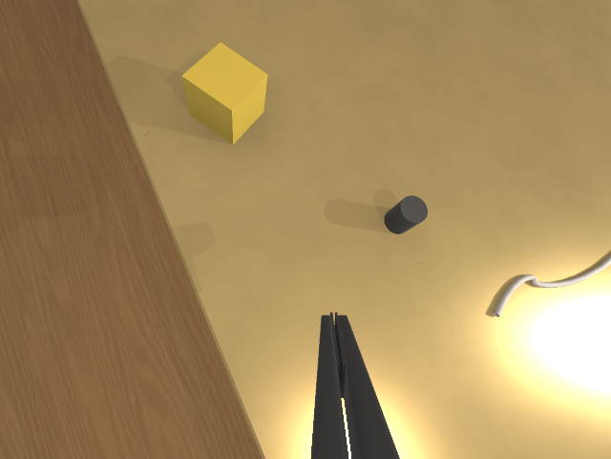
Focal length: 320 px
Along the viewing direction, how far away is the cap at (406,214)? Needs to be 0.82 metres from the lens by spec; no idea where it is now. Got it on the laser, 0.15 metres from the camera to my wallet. I'd say 0.24 metres.
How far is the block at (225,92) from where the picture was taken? Close to 0.22 metres.
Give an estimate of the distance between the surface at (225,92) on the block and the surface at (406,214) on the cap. approx 0.16 metres
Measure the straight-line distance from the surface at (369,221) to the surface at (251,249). 0.1 metres
